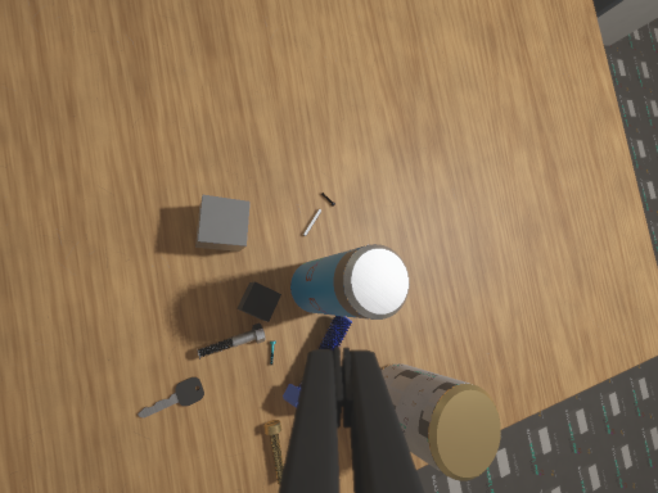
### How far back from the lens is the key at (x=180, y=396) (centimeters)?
31.3

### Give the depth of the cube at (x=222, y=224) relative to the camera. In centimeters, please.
30.9

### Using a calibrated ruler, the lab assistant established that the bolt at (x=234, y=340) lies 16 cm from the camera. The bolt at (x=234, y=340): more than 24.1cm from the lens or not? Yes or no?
no

